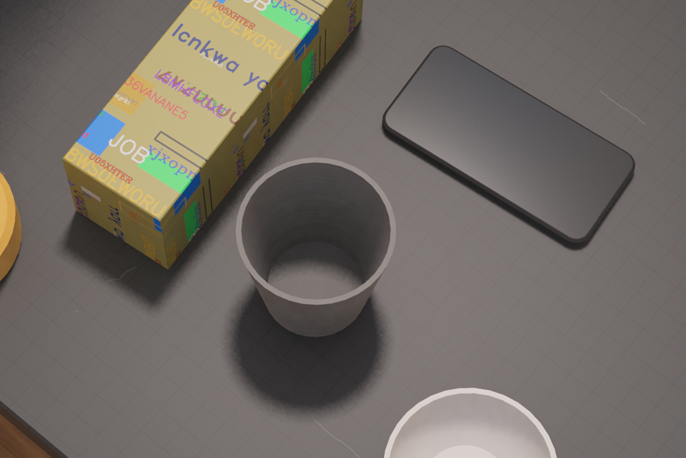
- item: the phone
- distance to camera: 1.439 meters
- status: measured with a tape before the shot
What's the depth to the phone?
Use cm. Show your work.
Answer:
Distance = 143.9 cm (as stated)
No estimate is needed, so the answer is 143.9 cm.
